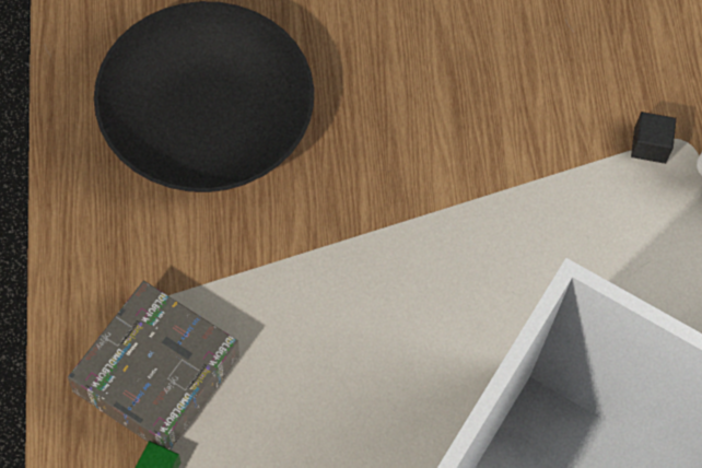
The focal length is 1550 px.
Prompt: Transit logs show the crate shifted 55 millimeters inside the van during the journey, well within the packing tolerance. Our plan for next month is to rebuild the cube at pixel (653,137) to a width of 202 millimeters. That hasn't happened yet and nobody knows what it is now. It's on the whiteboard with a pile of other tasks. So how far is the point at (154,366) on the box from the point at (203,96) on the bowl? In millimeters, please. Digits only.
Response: 219

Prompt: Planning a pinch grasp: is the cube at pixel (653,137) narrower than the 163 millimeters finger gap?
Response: Yes.

